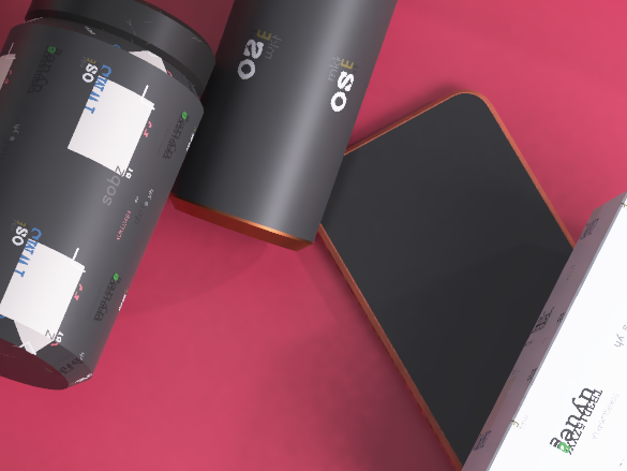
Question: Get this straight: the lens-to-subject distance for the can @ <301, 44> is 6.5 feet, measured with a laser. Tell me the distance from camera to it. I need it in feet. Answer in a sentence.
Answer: The distance from the camera to the can @ <301, 44> is 6.5 feet.

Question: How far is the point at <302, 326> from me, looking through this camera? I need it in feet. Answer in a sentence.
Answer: The z-distance from the camera to the point at <302, 326> is 6.7 feet.

